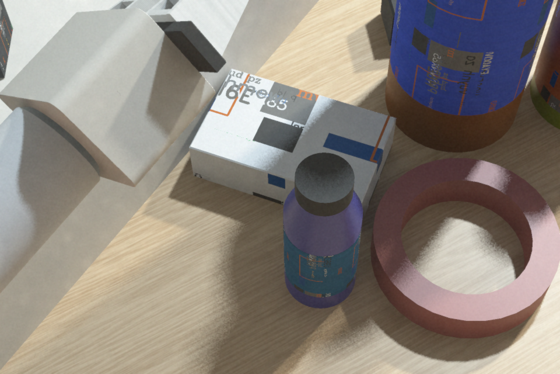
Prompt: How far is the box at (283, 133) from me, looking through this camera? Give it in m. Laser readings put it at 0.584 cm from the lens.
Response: I think there's been a mix-up: it looks like 0.584 meters, not 0.584 cm.

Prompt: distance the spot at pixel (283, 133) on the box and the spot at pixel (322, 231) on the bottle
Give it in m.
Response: 0.113 meters

